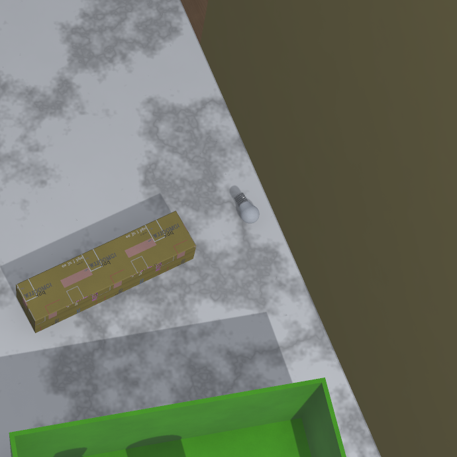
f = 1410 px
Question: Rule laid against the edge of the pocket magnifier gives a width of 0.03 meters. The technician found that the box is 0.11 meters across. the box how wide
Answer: 0.11 meters

